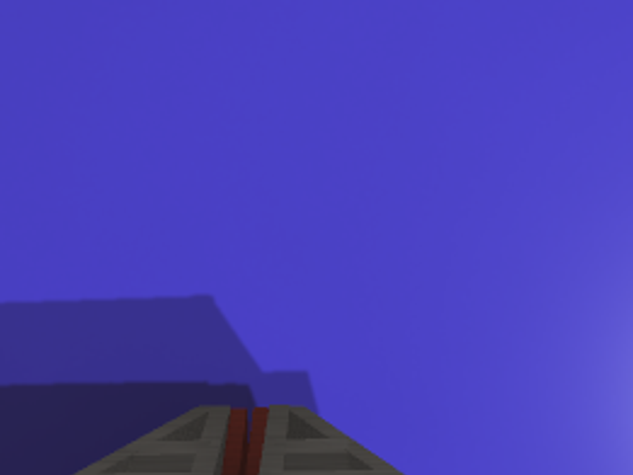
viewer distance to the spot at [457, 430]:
4.9in
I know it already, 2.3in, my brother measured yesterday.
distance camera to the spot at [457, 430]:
2.3in
